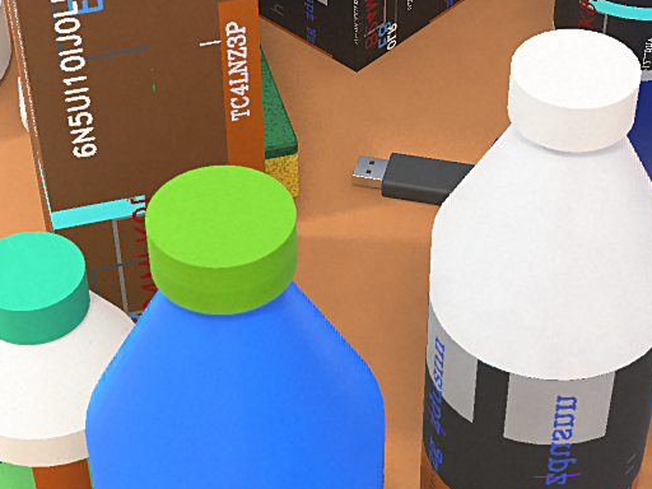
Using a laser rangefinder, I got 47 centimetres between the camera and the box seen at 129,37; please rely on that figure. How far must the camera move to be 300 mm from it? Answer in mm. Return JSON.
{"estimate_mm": 170}
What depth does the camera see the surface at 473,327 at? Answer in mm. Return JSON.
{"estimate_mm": 428}
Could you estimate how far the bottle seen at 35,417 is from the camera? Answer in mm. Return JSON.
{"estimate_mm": 450}
